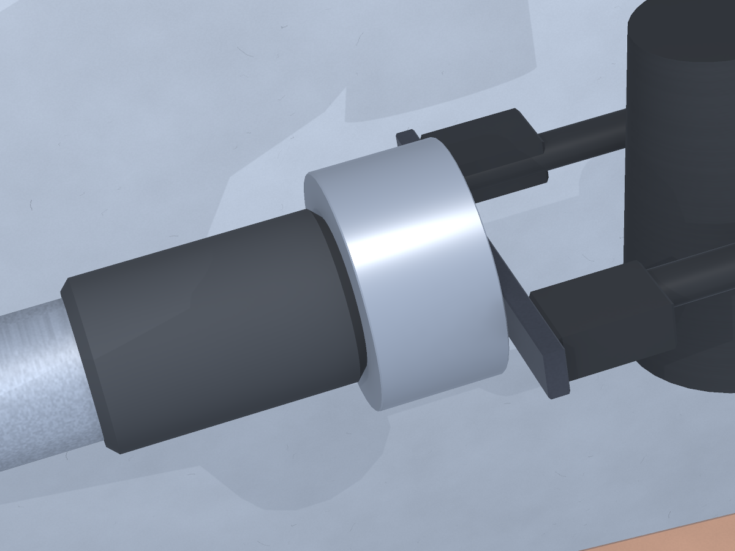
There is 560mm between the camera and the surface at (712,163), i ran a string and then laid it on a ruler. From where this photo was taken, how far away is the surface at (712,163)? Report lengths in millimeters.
560mm
